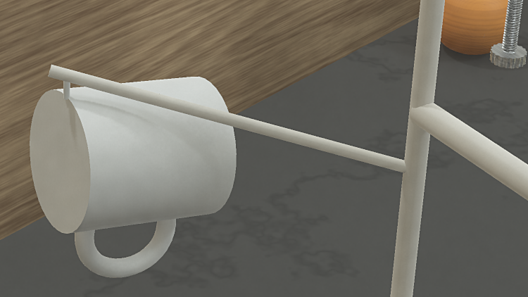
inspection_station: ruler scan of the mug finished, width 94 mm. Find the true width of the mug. 94 mm
